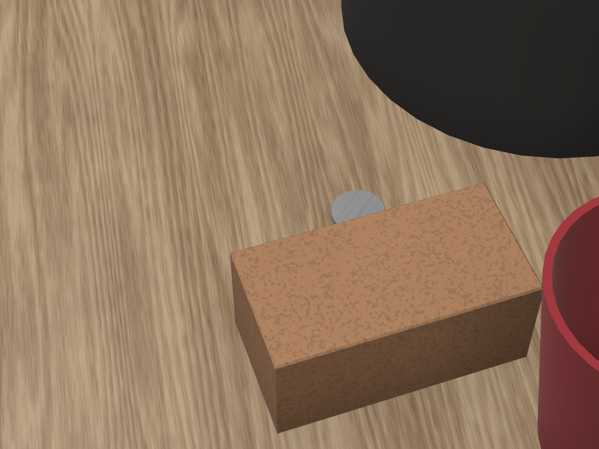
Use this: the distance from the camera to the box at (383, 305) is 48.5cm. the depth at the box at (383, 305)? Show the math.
Depth ≈ 48.5 cm (as stated)
So the depth is 48.5 cm.
